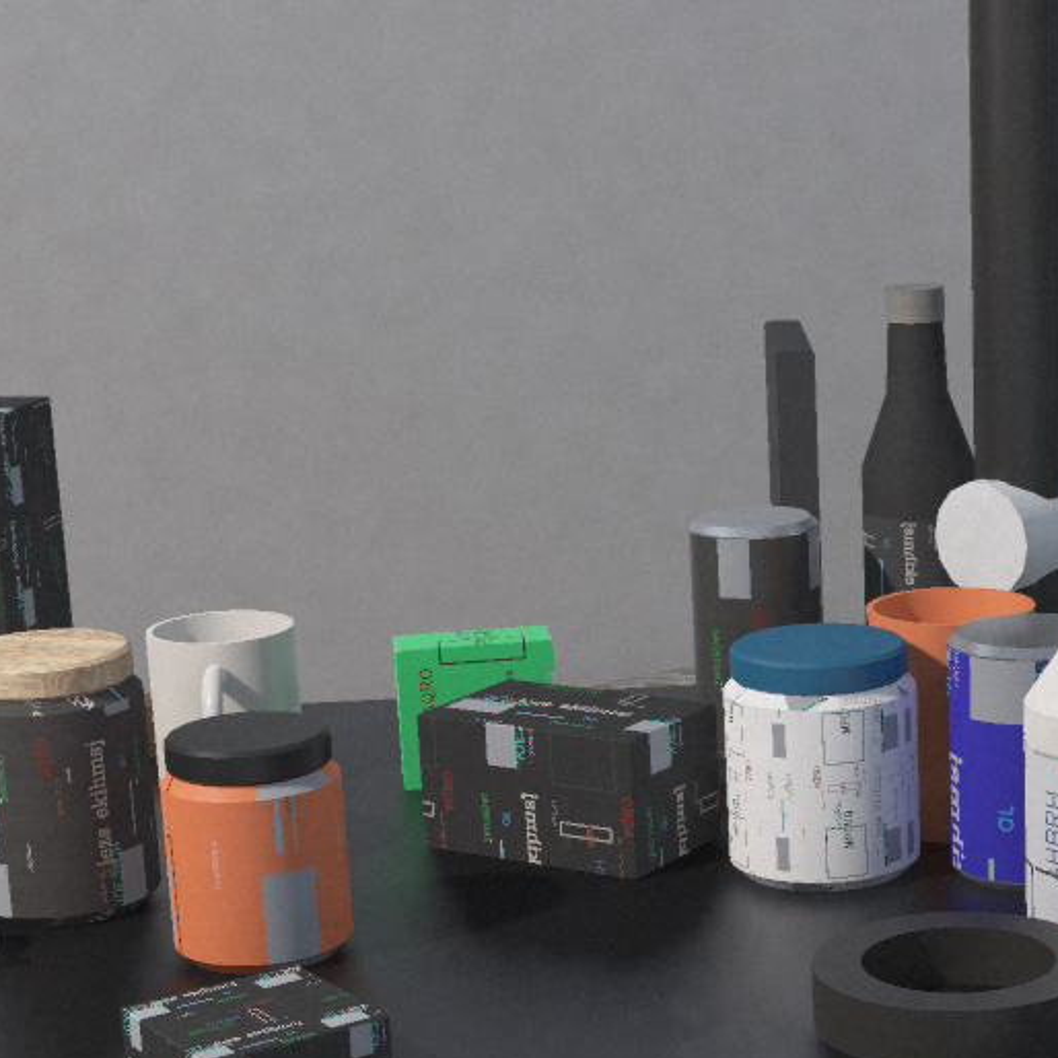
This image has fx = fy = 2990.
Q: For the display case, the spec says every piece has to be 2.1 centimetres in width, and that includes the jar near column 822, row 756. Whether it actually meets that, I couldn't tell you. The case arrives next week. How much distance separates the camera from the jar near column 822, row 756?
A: 130.2 centimetres
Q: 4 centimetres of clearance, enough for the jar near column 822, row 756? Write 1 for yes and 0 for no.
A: 0
